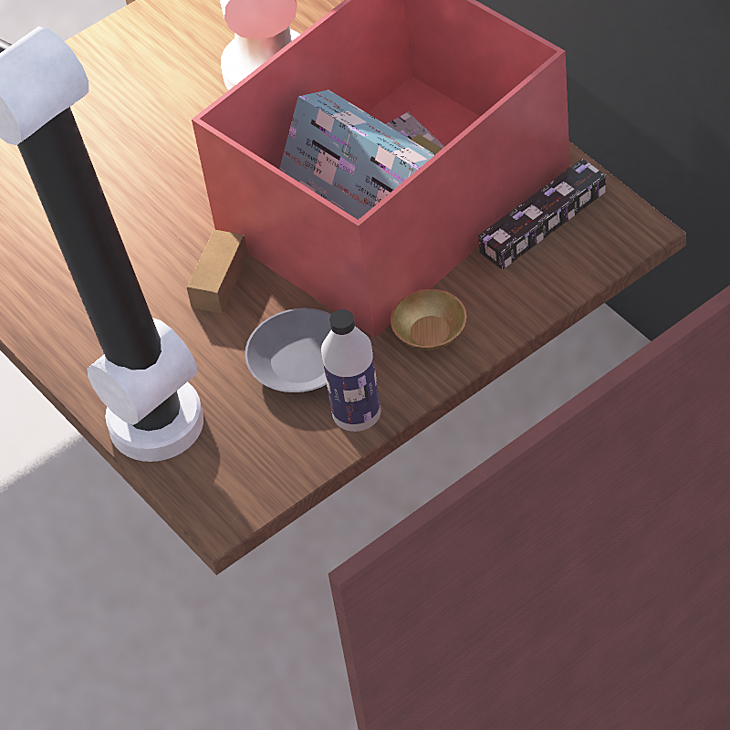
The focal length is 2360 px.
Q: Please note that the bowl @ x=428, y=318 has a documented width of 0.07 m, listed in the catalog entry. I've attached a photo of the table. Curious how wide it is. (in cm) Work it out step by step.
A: Real size = 7.0 cm (given)
So the width is 7.0 cm.
